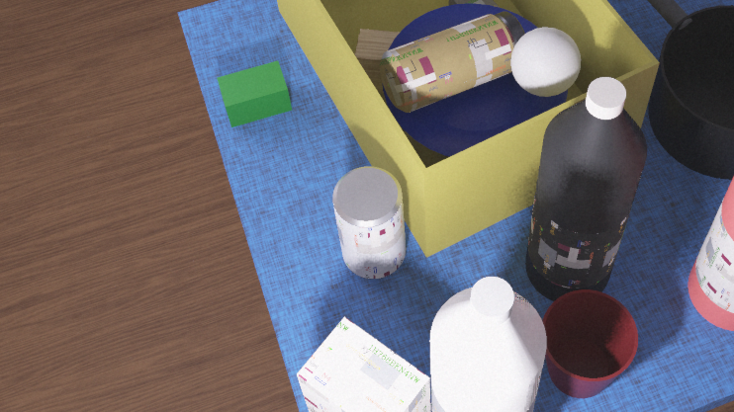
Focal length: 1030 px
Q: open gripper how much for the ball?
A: 6.9 cm
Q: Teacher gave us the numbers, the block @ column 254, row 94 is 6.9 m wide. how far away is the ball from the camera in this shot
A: 102.8 cm
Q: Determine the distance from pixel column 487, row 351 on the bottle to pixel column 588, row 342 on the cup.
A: 30.9 cm
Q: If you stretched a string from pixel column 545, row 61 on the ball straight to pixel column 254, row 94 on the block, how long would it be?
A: 33.2 cm
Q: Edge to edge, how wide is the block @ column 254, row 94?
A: 6.9 m can't be right. It looks like about 6.9 cm.
